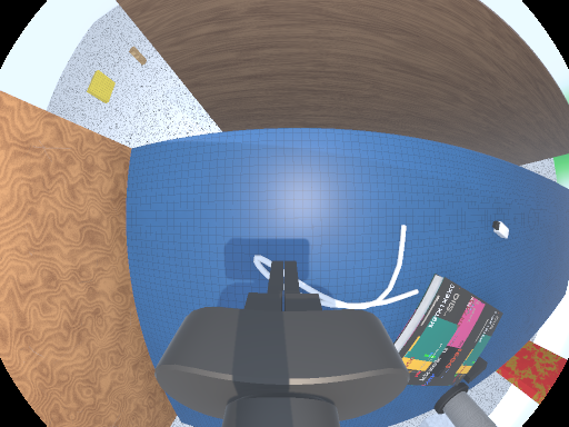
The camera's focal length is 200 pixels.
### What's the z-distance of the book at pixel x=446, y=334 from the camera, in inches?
approx. 6.9 inches

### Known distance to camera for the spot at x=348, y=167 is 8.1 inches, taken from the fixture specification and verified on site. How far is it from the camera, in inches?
8.1 inches

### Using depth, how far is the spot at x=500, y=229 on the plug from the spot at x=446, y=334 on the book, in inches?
approx. 7.3 inches

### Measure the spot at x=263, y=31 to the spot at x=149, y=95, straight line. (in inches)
approx. 59.2 inches

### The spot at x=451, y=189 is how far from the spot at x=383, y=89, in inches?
approx. 12.5 inches

